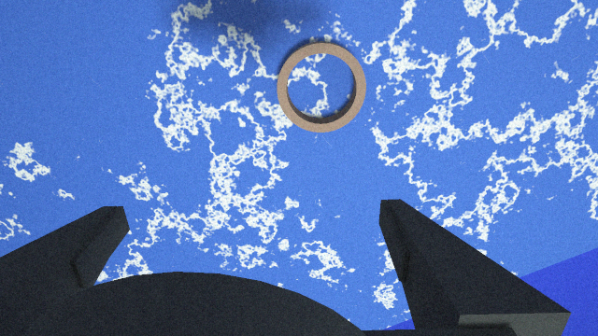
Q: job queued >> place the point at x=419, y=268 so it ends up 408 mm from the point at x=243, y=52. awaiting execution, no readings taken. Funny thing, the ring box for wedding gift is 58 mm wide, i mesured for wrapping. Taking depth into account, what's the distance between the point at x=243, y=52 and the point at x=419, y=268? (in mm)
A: 346 mm
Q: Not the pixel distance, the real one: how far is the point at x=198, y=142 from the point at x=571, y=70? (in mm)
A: 435 mm
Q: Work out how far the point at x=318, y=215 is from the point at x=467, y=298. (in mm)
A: 400 mm
